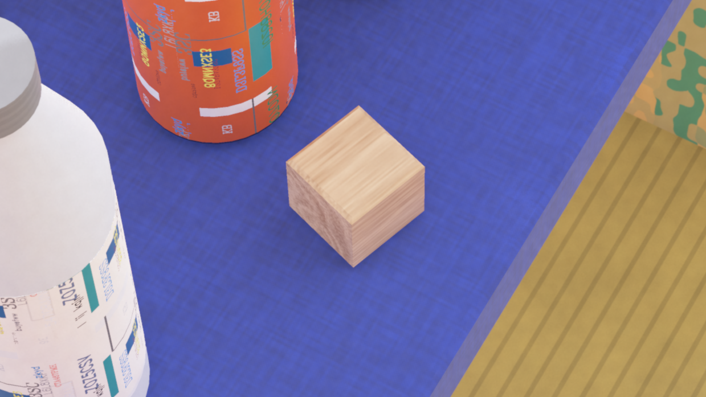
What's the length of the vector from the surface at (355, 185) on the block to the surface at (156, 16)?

0.081 m

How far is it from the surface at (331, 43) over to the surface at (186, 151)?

0.063 m

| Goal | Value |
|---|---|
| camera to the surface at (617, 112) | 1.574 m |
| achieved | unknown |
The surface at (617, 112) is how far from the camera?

0.864 m

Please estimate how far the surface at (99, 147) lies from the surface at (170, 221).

0.138 m

